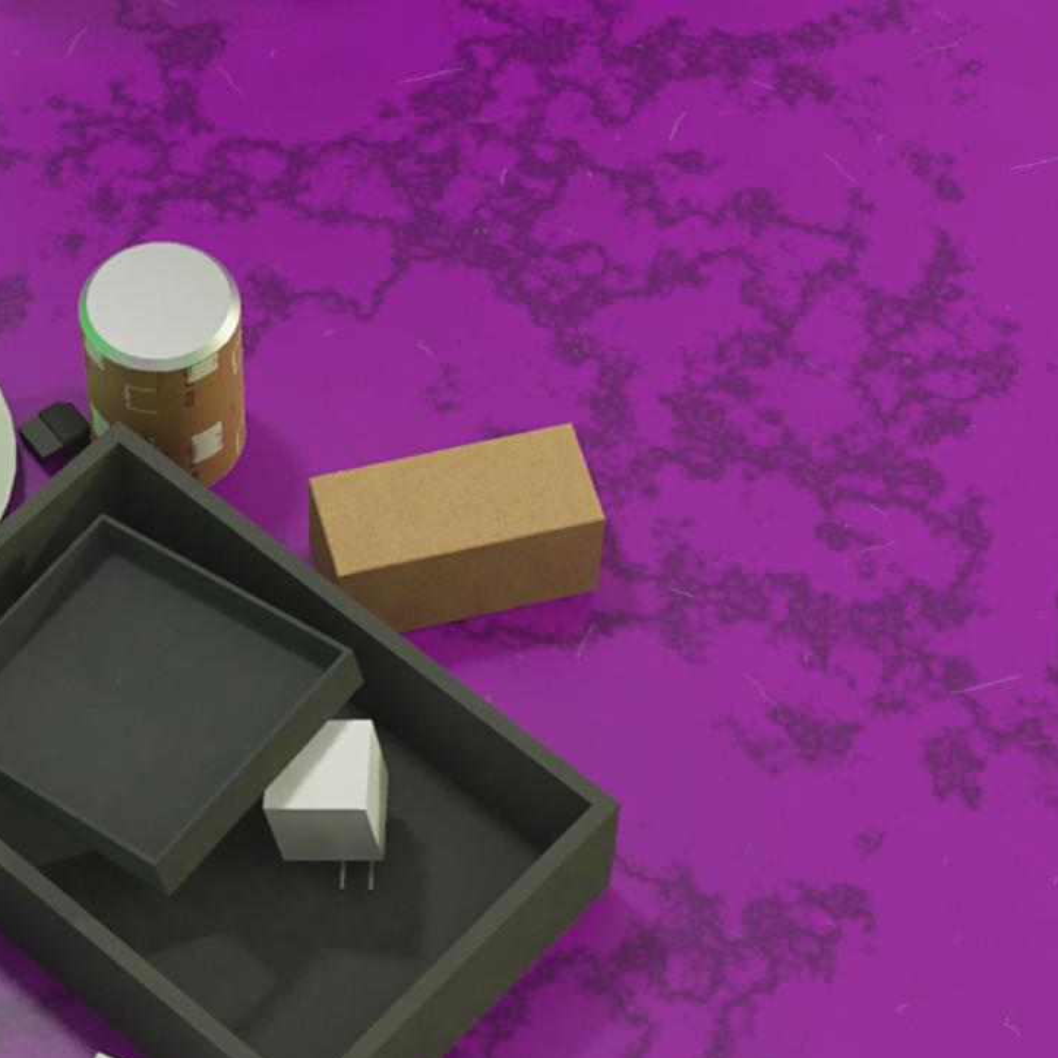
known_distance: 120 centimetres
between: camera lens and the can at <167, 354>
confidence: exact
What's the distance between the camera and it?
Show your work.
Distance from the camera = 120.0 cm (as stated)
There's nothing to calculate: the depth is 120.0 cm.
